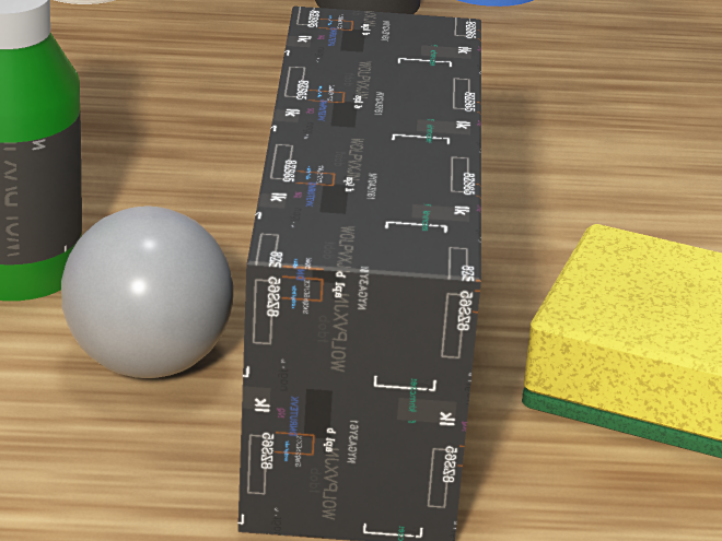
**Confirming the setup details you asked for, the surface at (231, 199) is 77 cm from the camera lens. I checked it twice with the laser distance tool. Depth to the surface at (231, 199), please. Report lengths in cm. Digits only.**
77

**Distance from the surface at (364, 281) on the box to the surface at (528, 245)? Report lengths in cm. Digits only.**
19.9

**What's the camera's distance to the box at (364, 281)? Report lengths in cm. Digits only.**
56.4

